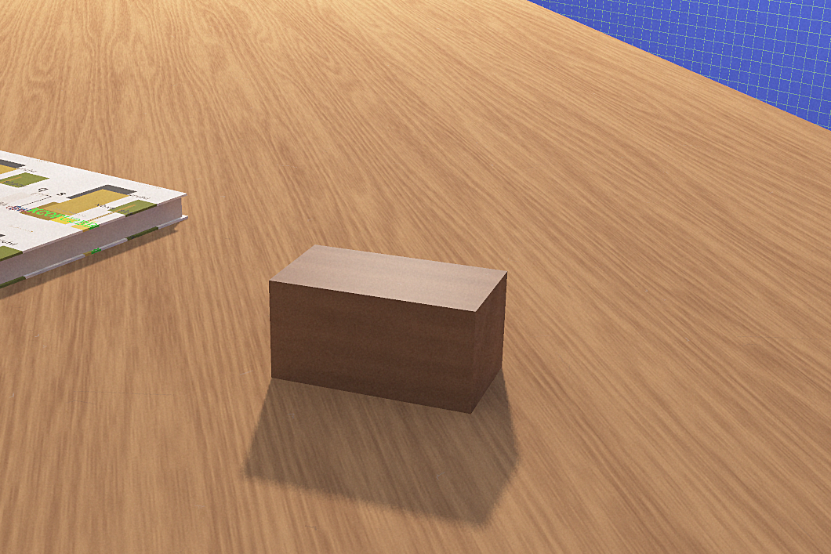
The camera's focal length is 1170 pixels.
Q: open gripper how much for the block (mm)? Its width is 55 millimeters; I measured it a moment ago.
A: 55 millimeters.
